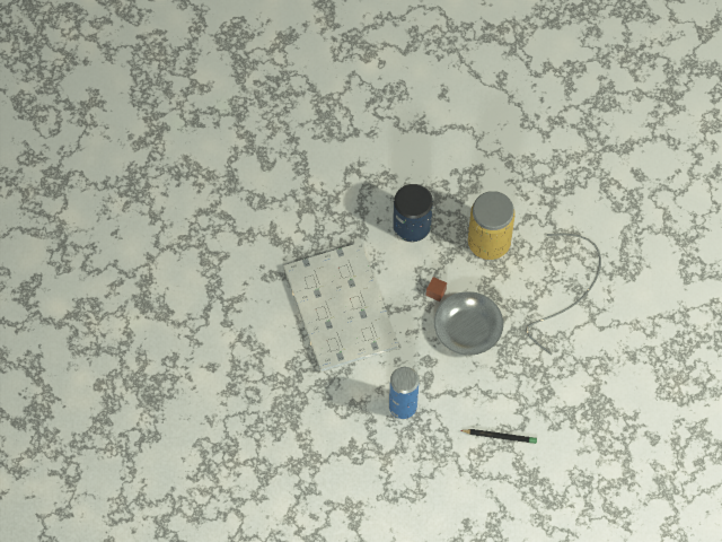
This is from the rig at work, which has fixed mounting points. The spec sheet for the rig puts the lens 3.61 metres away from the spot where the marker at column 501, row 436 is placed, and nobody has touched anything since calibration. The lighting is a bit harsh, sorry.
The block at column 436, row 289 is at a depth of 3.69 metres.
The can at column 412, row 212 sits 3.68 metres from the camera.
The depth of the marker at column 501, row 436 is 3.61 metres.
